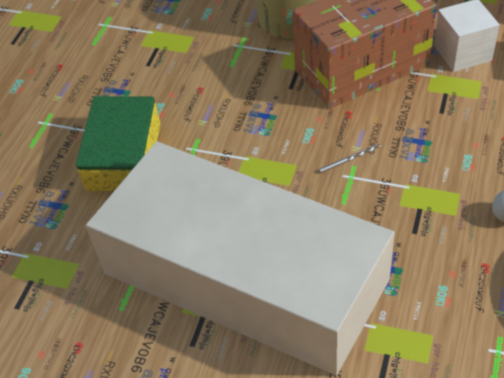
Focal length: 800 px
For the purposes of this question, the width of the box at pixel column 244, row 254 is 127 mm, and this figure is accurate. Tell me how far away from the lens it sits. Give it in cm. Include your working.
Actual span = 12.7 cm (as stated)
Endpoints: (208, 318), (267, 183)
Span in pixels = √((267 − 208)² + (318 − 183)²) = 147 px
Depth = focal length × actual span ÷ span in pixels = 800 × 12.7 ÷ 147 = 69.1 cm
